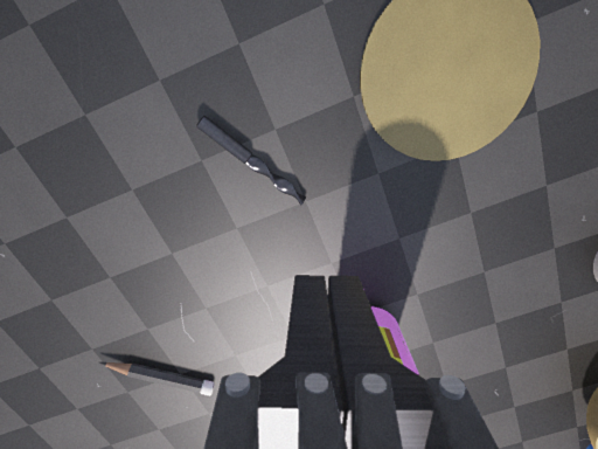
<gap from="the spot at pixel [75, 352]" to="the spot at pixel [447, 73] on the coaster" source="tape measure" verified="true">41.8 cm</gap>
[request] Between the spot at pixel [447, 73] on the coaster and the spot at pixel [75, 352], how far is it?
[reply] 41.8 cm.
